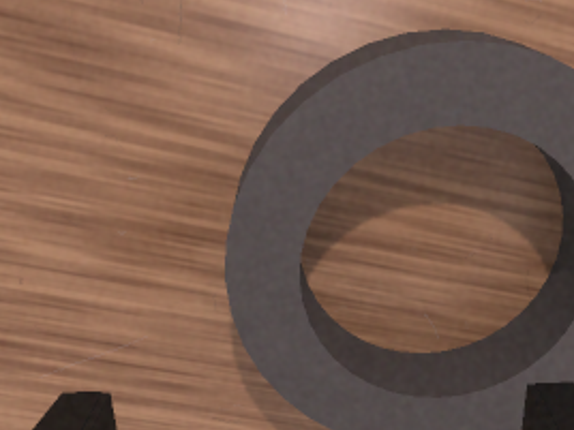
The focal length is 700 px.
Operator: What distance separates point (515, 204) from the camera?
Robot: about 0.193 m
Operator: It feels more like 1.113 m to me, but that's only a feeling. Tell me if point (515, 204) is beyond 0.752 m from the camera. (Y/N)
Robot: N
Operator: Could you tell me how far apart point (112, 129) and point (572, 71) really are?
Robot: about 0.114 m
